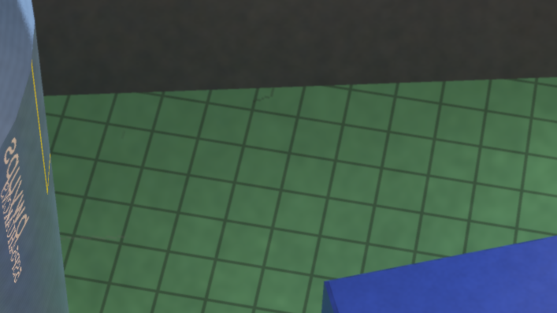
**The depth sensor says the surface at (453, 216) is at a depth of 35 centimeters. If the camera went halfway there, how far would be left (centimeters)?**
17.5

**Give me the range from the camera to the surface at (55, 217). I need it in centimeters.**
23.4

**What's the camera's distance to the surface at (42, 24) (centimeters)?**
34.8

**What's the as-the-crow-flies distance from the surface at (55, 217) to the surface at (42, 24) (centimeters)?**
12

